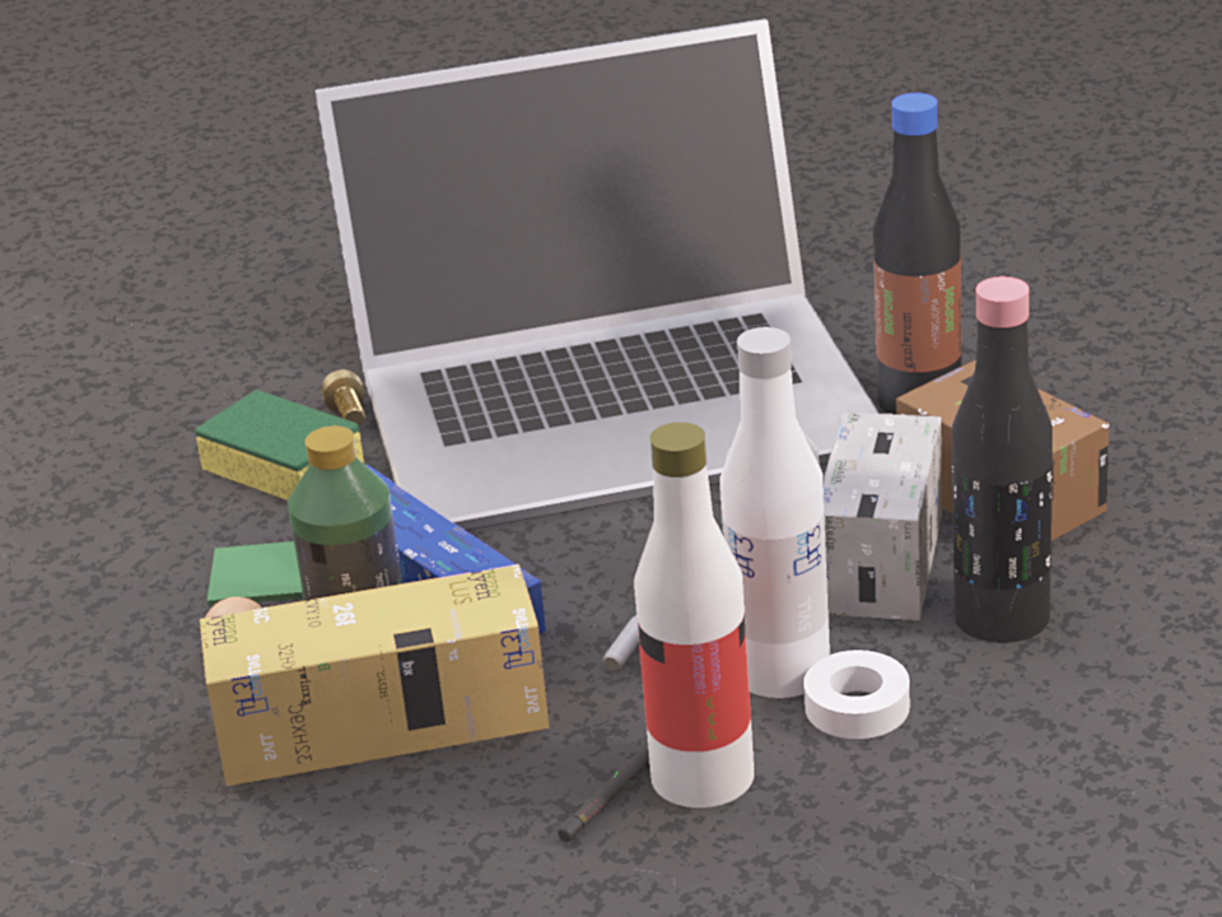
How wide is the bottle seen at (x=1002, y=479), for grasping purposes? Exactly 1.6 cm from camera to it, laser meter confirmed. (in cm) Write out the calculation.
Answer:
1.6 cm can't be right, so I'll go by the picture.
Distance ≈ 155.9 cm
Edge pixels: (952, 460), (1052, 460)
Span in the image = 1052 − 952 = 100 px
Focal length ≈ 2610 px
Real span = distance × span in the image / focal length = 155.9 × 100 / 2610 = 6.0 cm
